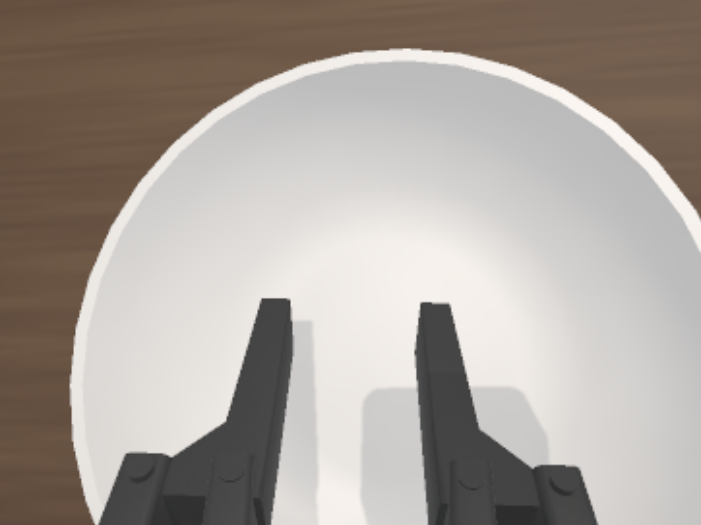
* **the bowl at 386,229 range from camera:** 6 inches
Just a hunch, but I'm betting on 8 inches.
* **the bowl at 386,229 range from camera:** 6 inches
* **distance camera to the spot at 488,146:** 6 inches
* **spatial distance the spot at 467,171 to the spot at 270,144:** 2 inches
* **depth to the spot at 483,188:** 6 inches
